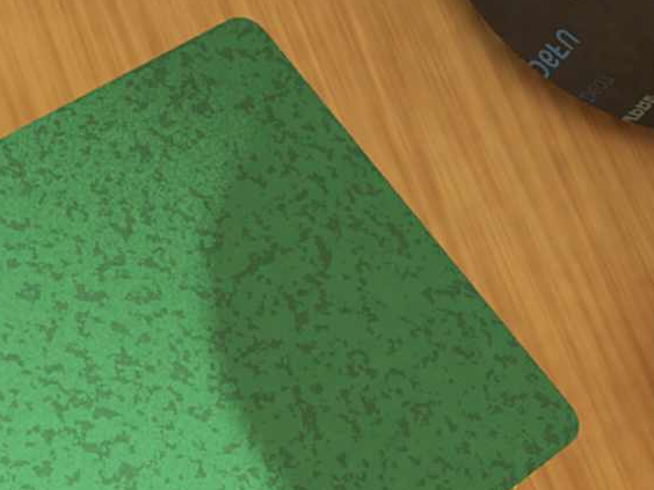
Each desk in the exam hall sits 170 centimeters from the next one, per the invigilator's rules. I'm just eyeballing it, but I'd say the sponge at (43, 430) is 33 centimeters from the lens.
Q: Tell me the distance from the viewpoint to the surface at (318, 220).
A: Approximately 28.2 centimeters.
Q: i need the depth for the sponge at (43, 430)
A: 25 centimeters or so.
